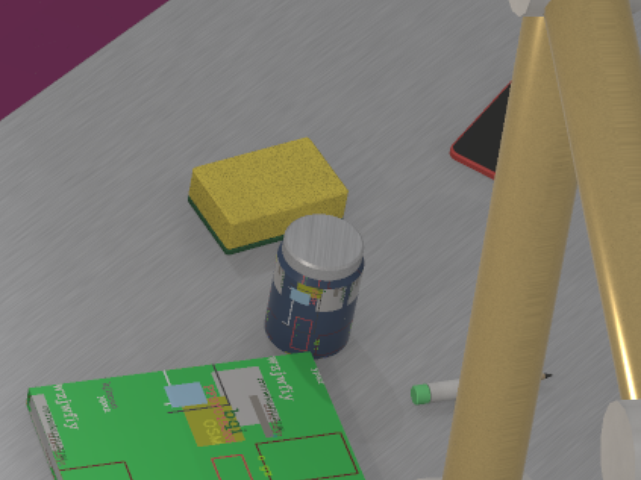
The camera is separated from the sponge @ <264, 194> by 4.08 meters.
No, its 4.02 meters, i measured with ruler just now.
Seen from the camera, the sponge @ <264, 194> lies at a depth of 4.02 meters.
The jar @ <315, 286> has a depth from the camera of 3.88 meters.
